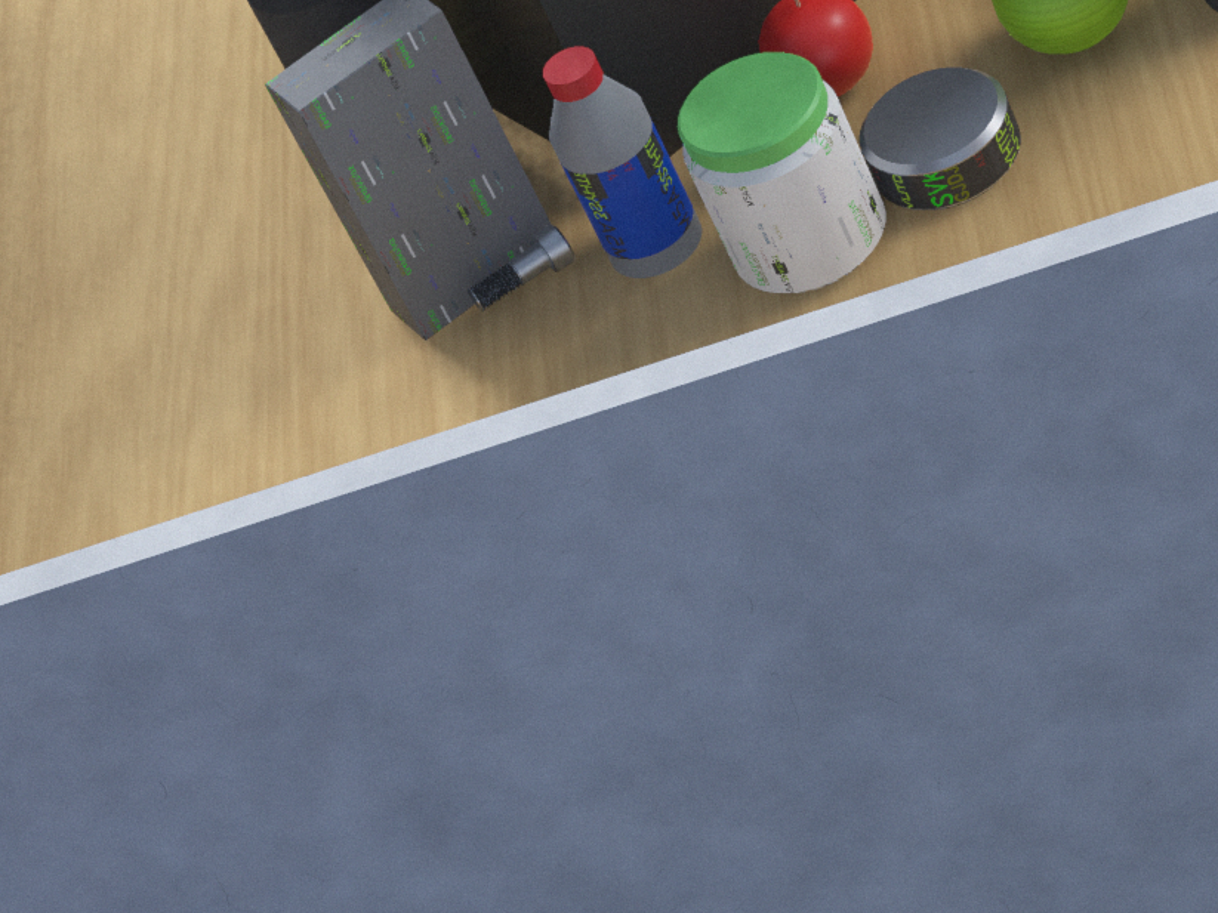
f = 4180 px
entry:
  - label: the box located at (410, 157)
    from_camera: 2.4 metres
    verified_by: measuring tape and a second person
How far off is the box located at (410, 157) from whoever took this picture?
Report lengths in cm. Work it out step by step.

Distance from the camera = 240.0 cm, as given
Answer: 240.0 cm
